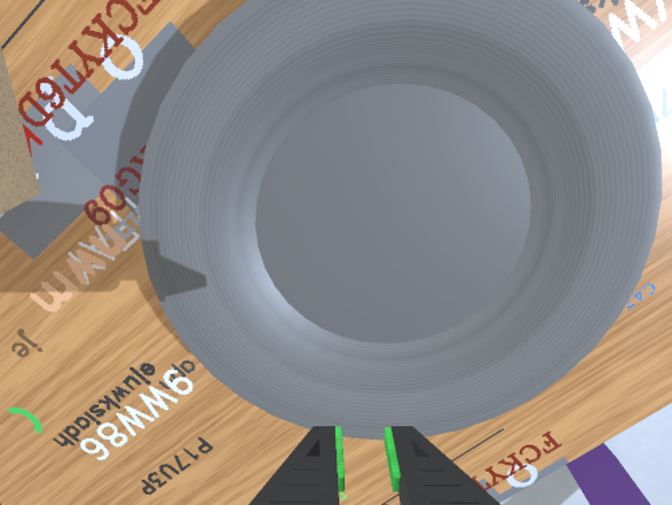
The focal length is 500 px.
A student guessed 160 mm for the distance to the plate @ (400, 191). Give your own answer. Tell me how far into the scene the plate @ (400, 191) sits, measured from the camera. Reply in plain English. I'd estimate 175 mm.
